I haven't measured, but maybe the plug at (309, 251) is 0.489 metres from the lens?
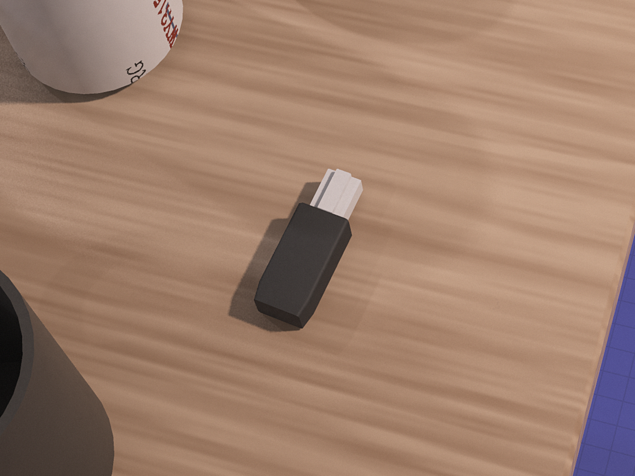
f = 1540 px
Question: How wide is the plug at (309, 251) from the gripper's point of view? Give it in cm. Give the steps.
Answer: Distance from the camera ≈ 48.1 cm
Edges: (284, 232), (339, 260)
Span in pixels = √((339 - 284)² + (260 - 232)²) = 62 px
Actual span = distance from the camera · span in pixels / focal length = 48.1 · 62 / 1540 = 1.9 cm
